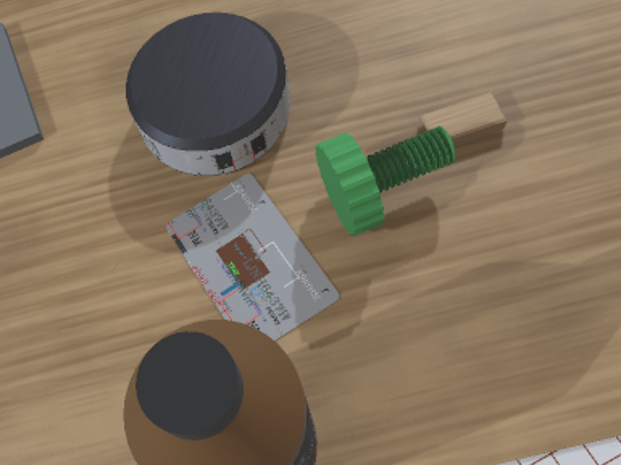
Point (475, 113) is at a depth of 38 cm.
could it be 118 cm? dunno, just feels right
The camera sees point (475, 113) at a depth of 38 cm.
